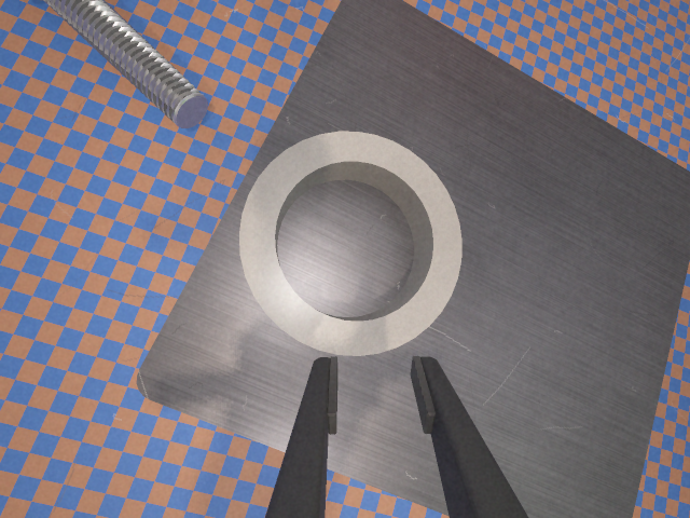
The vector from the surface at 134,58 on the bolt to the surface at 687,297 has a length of 35.1 centimetres.
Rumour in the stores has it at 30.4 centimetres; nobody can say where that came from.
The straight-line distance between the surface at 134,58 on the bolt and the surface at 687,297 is 35.1 centimetres.
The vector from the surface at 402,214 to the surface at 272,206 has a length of 7.5 centimetres.
